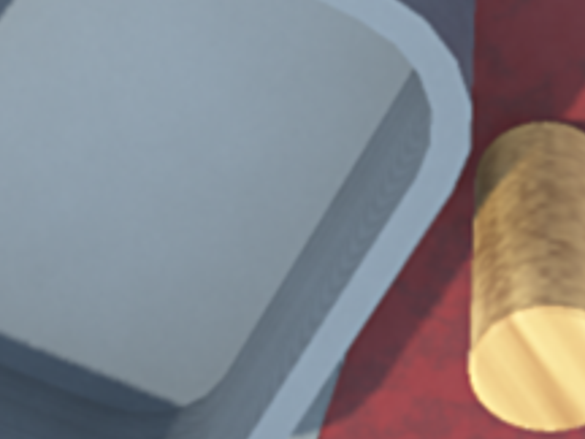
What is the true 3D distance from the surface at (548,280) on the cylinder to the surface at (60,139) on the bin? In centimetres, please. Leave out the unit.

12

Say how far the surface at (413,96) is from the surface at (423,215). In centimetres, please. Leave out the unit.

4

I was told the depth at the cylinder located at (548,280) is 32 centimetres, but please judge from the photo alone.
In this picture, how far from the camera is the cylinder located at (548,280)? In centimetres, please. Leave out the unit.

30

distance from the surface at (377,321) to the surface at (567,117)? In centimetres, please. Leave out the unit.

8

